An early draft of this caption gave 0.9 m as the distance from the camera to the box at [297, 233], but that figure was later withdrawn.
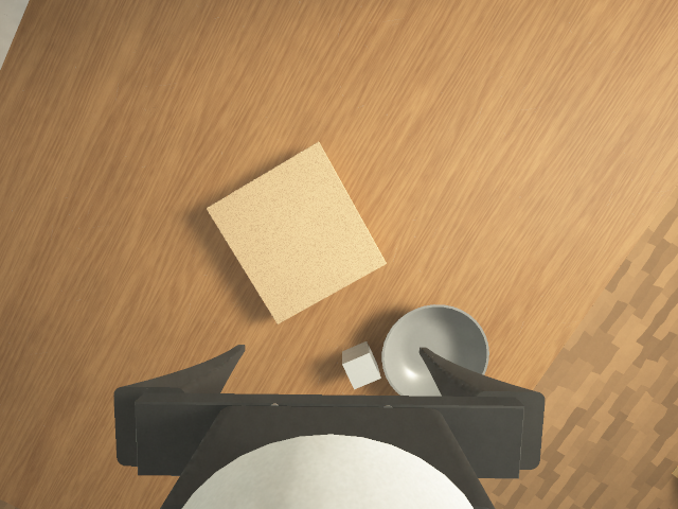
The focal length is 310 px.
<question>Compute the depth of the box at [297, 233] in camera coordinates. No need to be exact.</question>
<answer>0.38 m</answer>
